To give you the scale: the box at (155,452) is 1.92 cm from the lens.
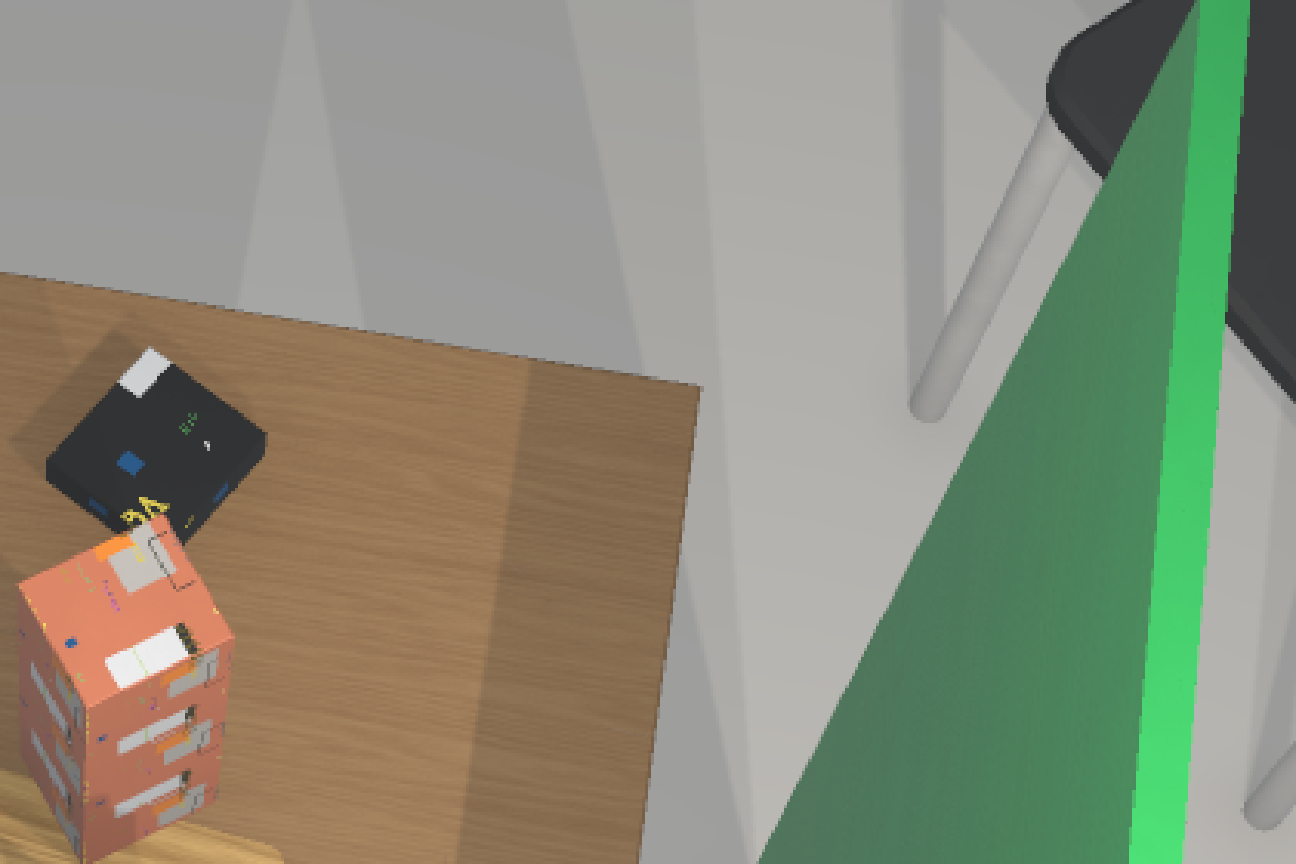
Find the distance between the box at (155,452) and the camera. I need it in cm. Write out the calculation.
1.92 cm can't be right, so I'll go by the picture.
Real size ≈ 7.8 cm
Opposite edges: (98, 405), (214, 507)
Apparent size = √((214 - 98)² + (507 - 405)²) = 154 px
Focal length ≈ 3920 px
Depth = focal length · real size / apparent size = 3920 · 7.8 / 154 = 198.5 cm
